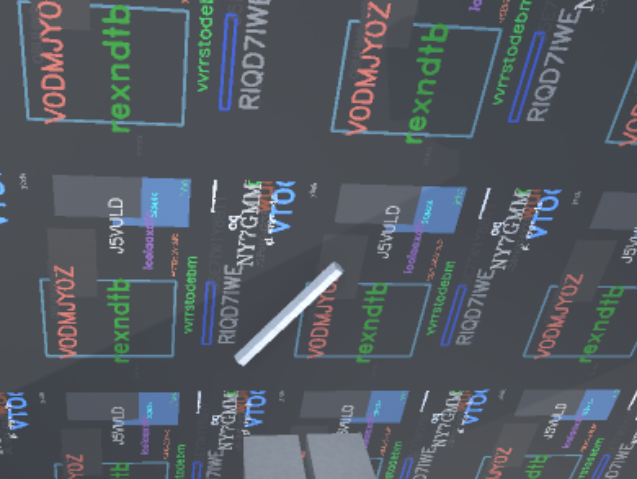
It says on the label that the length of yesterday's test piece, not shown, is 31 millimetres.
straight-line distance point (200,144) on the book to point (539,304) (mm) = 91
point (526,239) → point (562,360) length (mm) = 41
